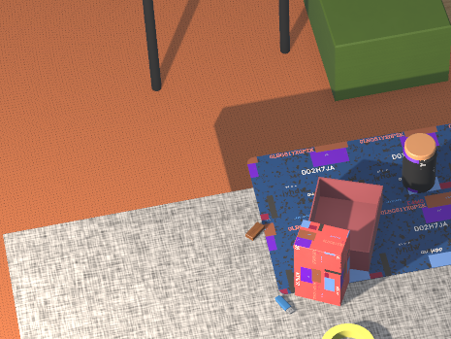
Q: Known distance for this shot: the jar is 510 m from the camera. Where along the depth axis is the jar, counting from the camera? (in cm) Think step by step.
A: 510 m can't be right, so I'll go by the picture.
Actual span ~ 6.9 cm
Endpoints: (402, 162), (435, 163)
Span in the image = sqrt((435 - 402)**2 + (163 - 162)**2) = 33 px
Focal length ~ 2020 px
Depth = focal length * actual span / span in the image = 2020 * 6.9 / 33 = 422.4 cm
